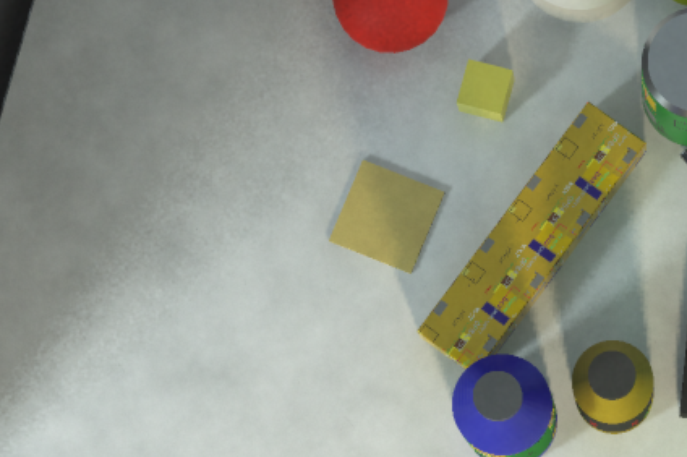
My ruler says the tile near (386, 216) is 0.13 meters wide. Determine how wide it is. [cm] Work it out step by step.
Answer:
True size = 13.0 cm (given)
So the width is 13.0 cm.
